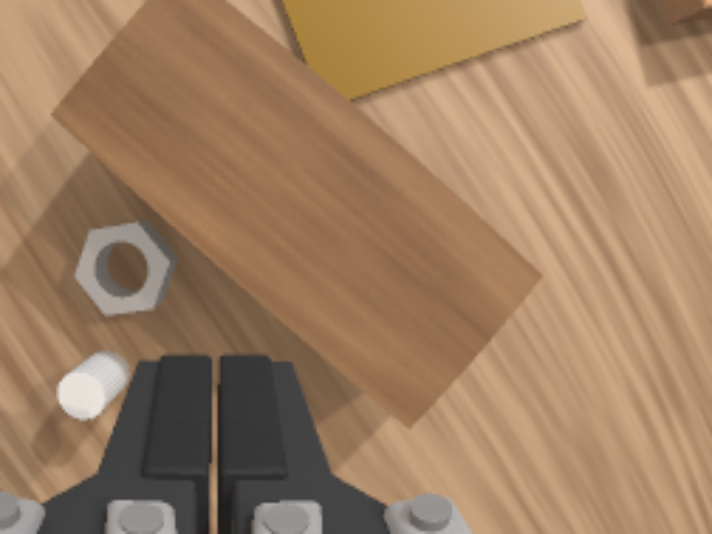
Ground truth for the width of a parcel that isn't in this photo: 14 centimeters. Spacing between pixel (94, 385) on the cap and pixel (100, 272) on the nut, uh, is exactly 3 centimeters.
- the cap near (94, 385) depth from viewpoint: 14 centimeters.
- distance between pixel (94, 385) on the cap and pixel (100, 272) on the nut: 3 centimeters.
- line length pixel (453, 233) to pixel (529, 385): 7 centimeters.
